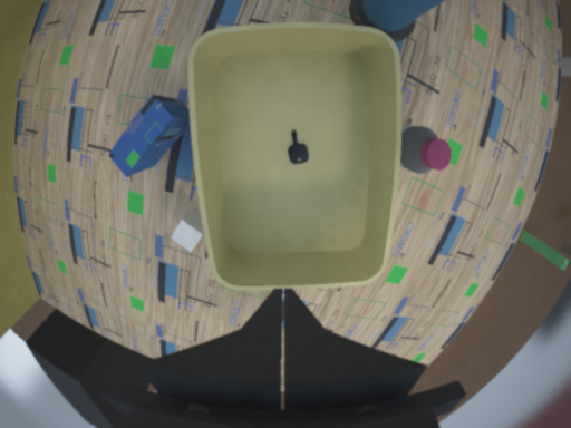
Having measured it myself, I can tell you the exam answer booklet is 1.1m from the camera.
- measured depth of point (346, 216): 0.33m
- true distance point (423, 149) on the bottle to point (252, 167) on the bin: 0.2m
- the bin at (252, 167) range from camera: 0.3m
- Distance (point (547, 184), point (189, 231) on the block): 2.61m
